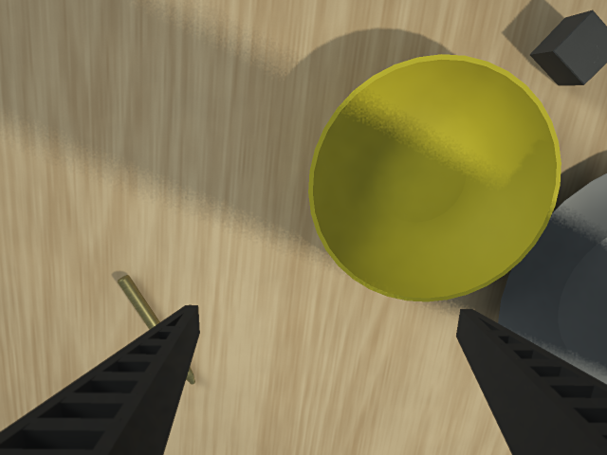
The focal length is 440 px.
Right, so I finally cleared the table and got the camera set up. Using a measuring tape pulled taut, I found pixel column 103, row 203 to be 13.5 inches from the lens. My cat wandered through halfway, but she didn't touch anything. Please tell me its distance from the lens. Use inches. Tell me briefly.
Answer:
You said it's 13.5 inches.
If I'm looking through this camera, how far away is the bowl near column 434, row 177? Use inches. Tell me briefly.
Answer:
That's 13.1 inches.
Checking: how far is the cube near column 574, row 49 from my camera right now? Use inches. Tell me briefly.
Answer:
The depth is 11 inches.
